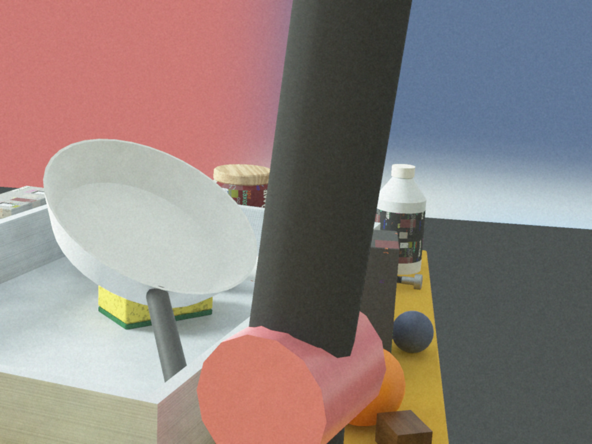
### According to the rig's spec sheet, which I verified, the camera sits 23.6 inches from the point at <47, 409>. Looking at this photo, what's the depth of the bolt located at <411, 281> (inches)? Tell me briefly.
41 inches.

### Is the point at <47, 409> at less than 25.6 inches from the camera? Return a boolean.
true

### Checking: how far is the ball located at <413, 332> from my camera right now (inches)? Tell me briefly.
It's 33 inches away.

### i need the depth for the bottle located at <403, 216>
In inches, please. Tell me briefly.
Depth: 42.6 inches.

